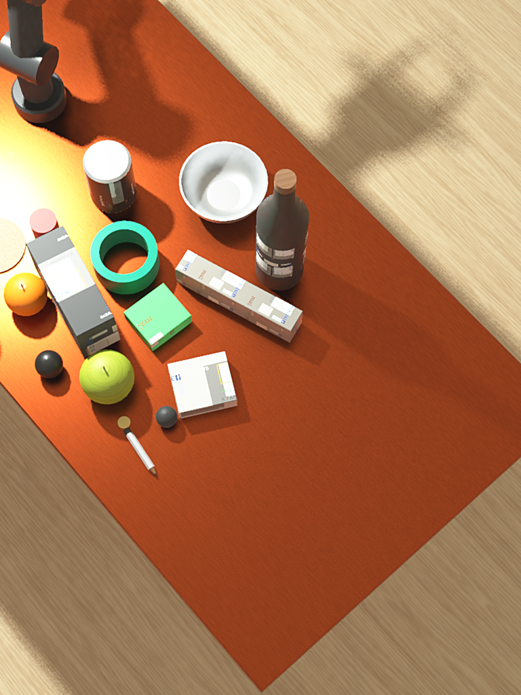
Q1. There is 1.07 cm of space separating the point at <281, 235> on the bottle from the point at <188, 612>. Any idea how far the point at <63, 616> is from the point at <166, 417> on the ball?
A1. 0.87 metres

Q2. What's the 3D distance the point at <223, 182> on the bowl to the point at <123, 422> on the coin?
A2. 0.43 metres

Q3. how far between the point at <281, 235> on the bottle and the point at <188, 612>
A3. About 1.07 metres, going by the photo. Is 1.07 cm a typo?

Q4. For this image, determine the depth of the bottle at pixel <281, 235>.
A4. 1.76 metres

